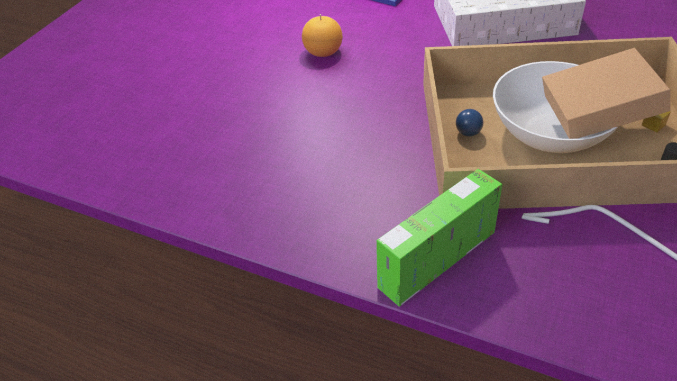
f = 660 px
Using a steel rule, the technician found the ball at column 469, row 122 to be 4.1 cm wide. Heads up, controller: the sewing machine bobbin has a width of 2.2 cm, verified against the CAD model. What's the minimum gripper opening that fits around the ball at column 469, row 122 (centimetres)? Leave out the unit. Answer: 4.1
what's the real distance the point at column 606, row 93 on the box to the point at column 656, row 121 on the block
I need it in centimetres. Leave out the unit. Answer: 13.6
